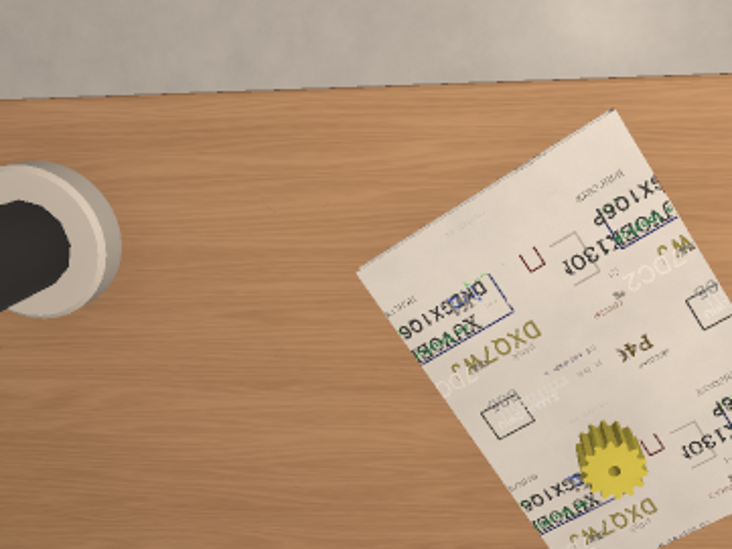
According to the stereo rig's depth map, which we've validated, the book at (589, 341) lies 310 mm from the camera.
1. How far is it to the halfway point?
155 mm.
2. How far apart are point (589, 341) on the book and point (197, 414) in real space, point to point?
203 mm.
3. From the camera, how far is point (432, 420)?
346 mm.
